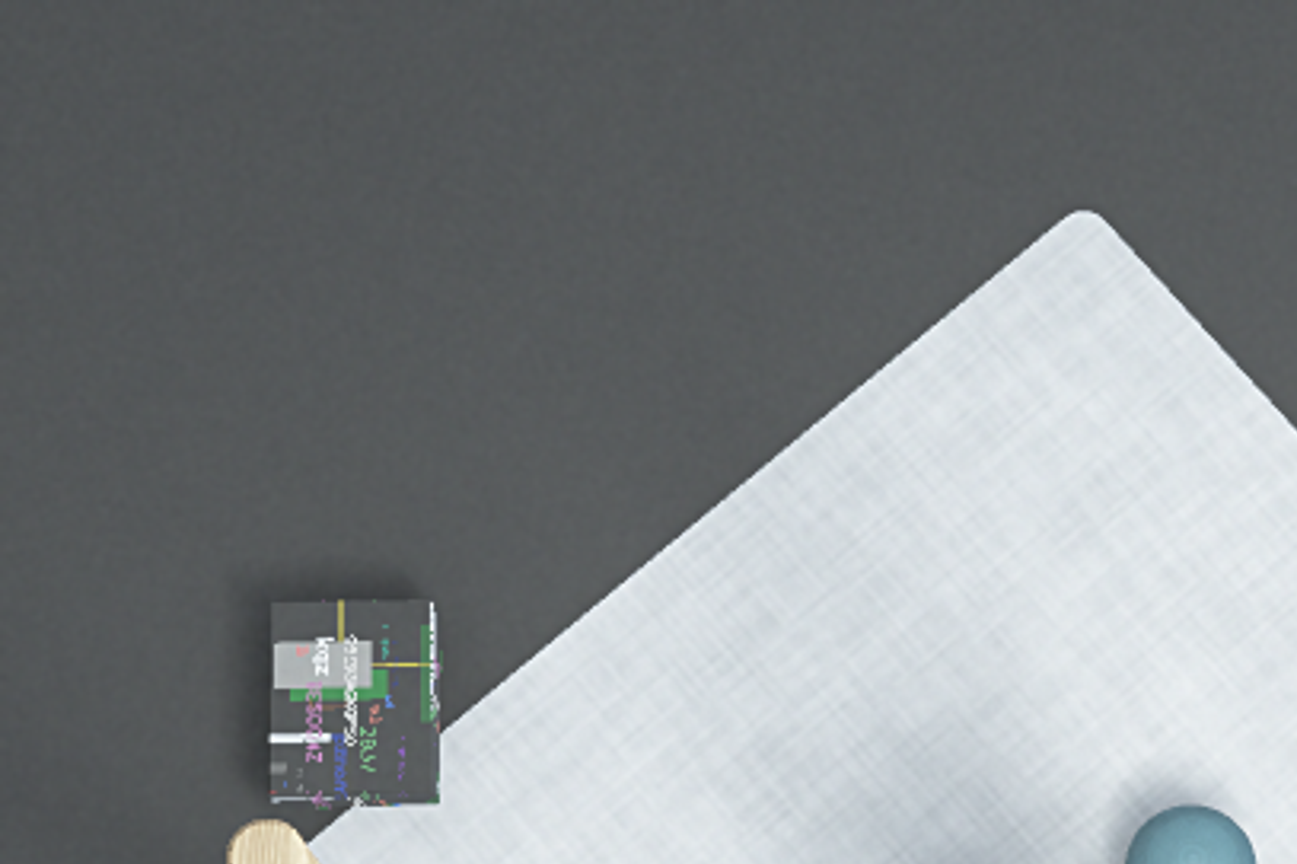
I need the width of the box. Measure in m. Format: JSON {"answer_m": 0.07}
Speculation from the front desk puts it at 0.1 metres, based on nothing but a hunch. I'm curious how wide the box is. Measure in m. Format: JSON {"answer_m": 0.07}
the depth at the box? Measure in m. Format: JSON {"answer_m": 2.06}
